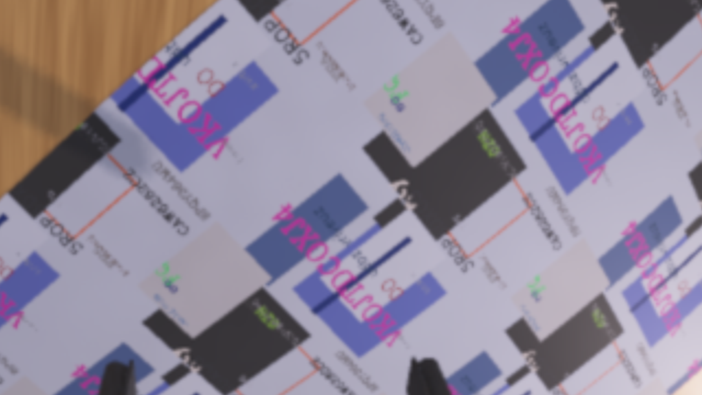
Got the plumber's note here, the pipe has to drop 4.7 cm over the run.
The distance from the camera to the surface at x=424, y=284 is 18.6 cm.
